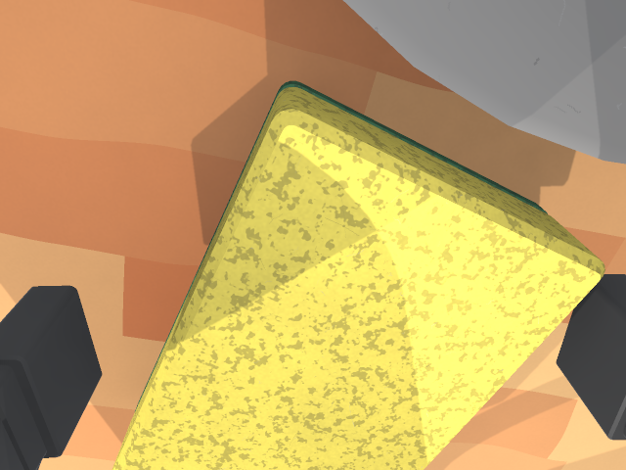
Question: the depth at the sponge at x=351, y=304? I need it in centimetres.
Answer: The sponge at x=351, y=304 sits about 8.7 centimeters away.

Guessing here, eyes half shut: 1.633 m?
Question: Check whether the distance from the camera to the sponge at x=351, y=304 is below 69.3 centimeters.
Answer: Yes.

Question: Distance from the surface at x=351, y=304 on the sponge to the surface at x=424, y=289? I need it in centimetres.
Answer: roughly 1.4 centimeters

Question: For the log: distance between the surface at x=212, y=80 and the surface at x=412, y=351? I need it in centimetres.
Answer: It's about 6.9 centimeters.

